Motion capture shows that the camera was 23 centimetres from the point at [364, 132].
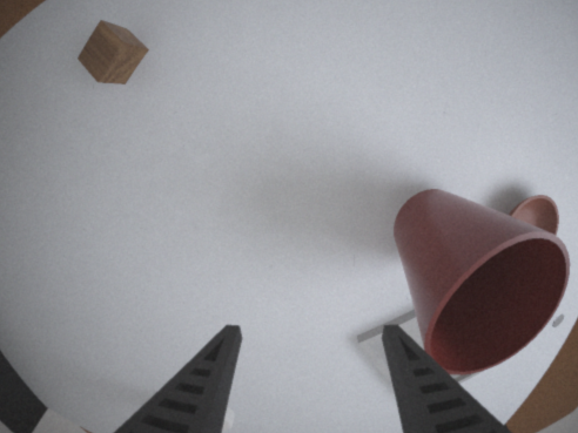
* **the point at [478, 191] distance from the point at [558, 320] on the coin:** 35.6 centimetres
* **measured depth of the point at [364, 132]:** 23 centimetres
